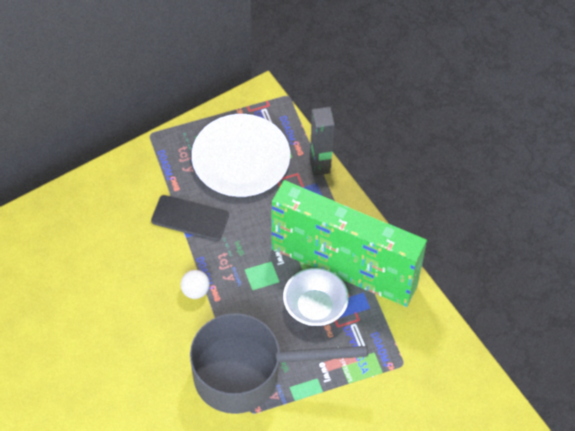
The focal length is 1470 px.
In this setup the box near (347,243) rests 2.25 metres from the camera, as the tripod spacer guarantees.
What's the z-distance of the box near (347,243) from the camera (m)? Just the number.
2.25

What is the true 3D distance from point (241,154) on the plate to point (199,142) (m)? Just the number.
0.07

